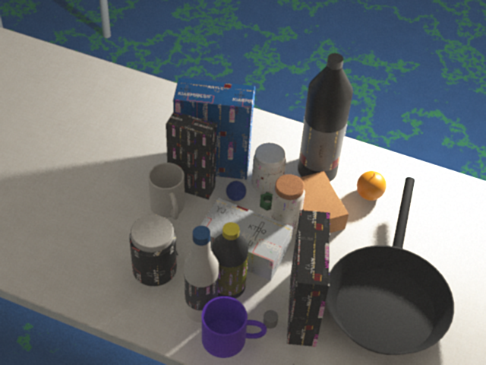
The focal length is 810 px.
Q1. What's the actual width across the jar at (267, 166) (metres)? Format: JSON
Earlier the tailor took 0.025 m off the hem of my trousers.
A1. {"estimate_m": 0.07}

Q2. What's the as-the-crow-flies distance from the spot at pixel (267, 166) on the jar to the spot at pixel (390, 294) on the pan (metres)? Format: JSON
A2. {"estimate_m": 0.35}

